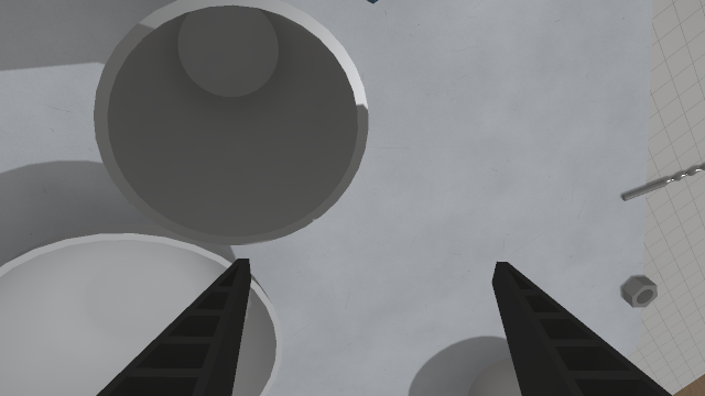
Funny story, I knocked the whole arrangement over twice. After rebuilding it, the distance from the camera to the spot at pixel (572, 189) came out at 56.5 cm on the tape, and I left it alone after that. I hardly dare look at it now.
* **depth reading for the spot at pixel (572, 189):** 56.5 cm
